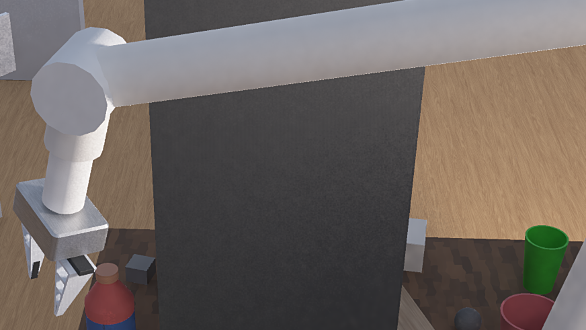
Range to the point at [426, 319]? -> 157 cm.
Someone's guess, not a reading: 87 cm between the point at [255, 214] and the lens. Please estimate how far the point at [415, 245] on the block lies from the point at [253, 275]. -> 39 cm.
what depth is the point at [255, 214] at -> 129 cm.
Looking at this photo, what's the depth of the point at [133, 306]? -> 141 cm.
